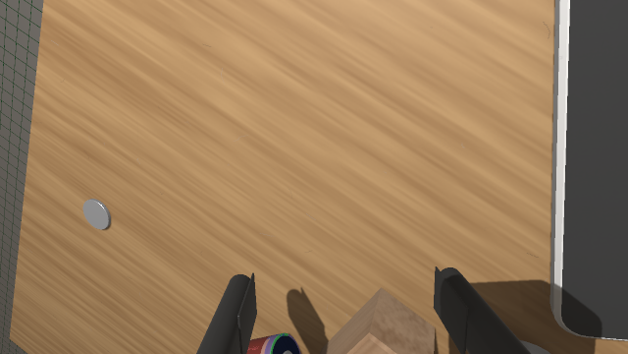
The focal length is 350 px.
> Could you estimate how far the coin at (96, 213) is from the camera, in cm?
approx. 20.5 centimetres
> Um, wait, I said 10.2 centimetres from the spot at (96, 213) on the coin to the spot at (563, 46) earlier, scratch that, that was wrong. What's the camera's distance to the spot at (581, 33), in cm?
approx. 9.9 centimetres
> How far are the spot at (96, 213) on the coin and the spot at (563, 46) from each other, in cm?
approx. 23.1 centimetres
